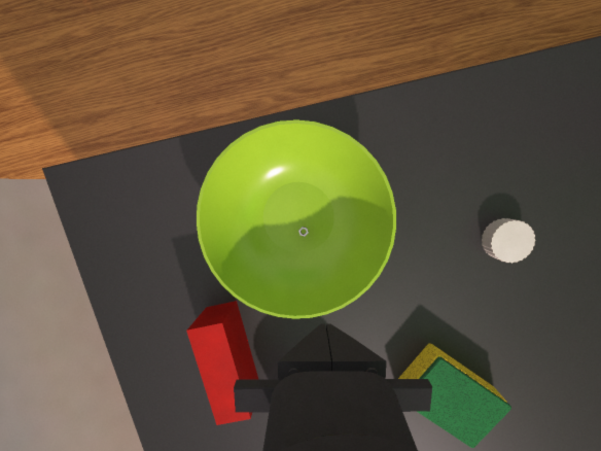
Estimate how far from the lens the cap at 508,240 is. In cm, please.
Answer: About 30.8 centimetres.
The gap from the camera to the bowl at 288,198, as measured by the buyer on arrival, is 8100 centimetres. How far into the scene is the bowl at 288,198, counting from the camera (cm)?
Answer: 8100 centimetres can't be right. It looks like about 32.7 centimetres.
